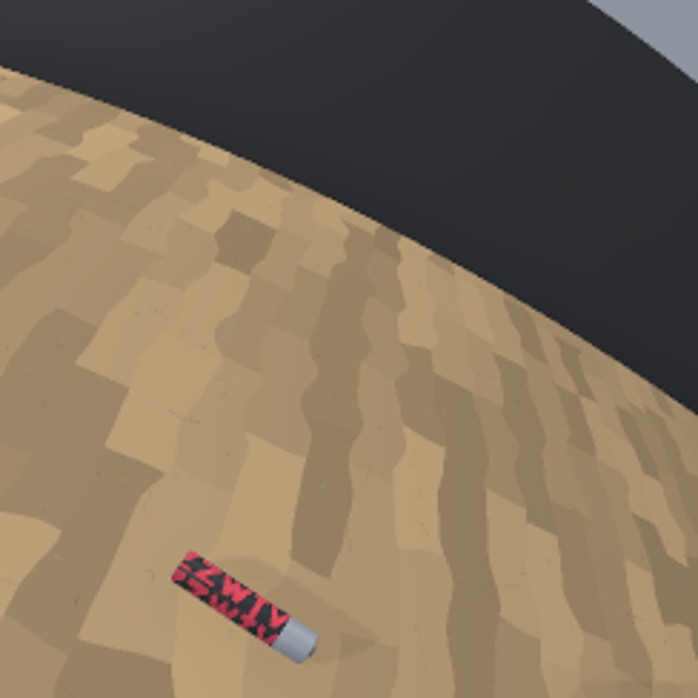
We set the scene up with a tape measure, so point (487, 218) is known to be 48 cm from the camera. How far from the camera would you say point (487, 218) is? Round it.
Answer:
48 cm
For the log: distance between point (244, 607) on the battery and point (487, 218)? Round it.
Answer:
37 cm
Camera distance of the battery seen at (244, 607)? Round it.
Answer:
17 cm
